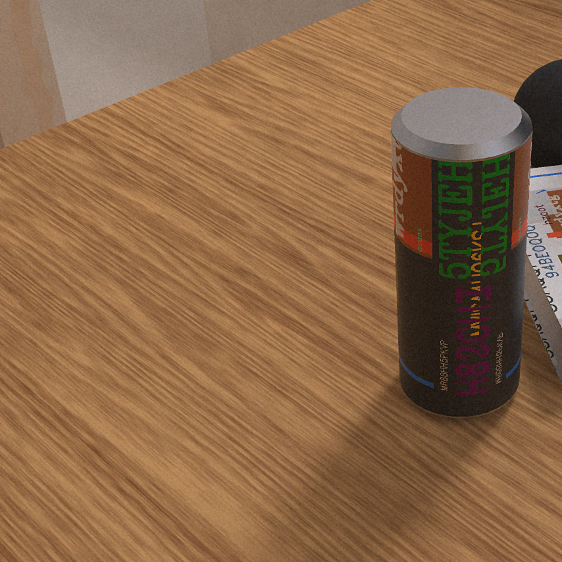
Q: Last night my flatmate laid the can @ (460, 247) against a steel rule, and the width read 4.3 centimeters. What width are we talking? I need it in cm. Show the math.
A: Actual size = 4.3 cm (your figure)
No estimate is needed, so the answer is 4.3 cm.
